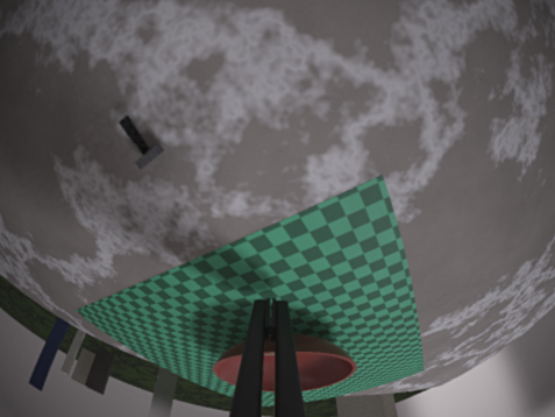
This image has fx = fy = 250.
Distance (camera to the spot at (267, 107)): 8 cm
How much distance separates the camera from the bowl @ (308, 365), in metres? 0.188 metres.
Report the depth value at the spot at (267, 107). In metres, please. You said it's 0.08 metres.
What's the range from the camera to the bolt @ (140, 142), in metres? That's 0.079 metres.
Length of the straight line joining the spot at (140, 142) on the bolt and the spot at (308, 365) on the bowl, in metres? Straight line: 0.213 metres.
